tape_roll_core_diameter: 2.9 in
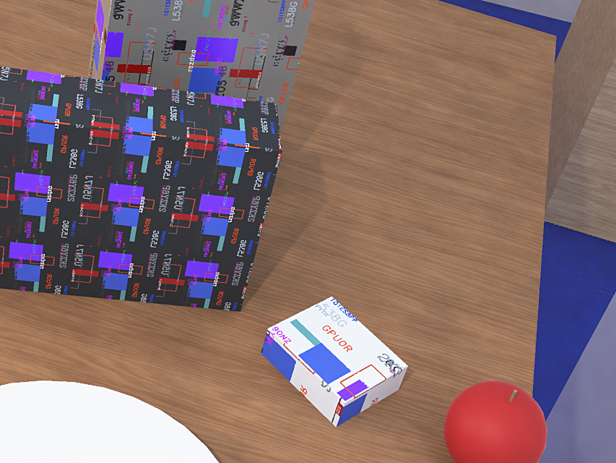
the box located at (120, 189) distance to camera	33 in
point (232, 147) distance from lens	32 in
